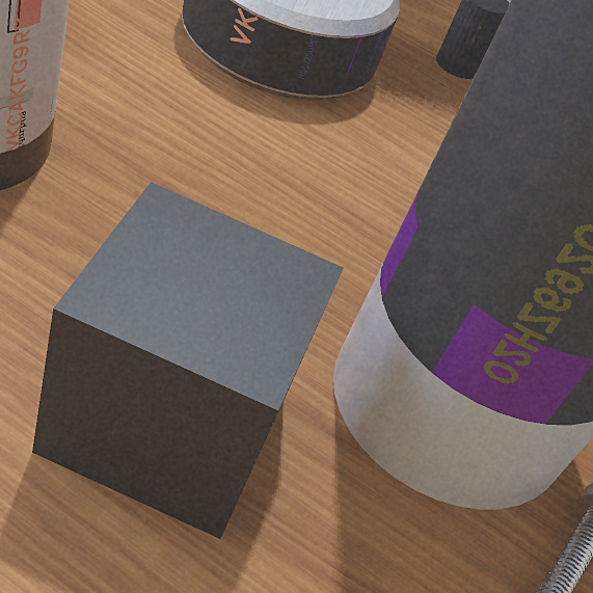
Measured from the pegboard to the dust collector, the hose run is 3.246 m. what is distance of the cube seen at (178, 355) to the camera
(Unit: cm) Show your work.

Actual size ≈ 5.3 cm
Edge pixels: (58, 302), (282, 403)
Size in pixels = sqrt((282 - 58)^2 + (403 - 302)^2) = 246 px
Focal length ≈ 960 px
Distance from the camera = focal length * actual size / size in pixels = 960 * 5.3 / 246 = 20.7 cm
